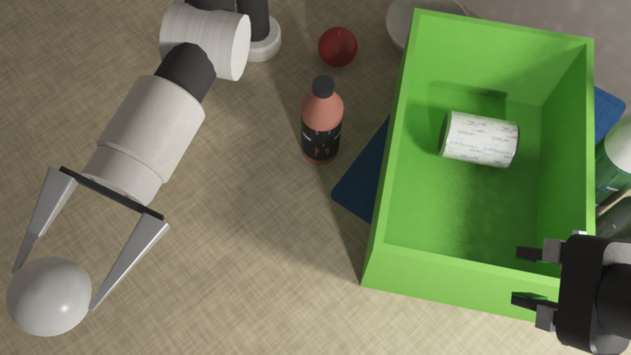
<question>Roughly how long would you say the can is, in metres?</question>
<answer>About 0.117 m</answer>
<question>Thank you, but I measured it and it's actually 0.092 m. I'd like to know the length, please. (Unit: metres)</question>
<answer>0.092 m</answer>
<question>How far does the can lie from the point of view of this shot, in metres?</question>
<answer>About 0.667 m</answer>
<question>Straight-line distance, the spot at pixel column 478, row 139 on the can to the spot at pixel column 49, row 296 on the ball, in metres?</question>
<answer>About 0.494 m</answer>
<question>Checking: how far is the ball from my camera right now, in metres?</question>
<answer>About 0.35 m</answer>
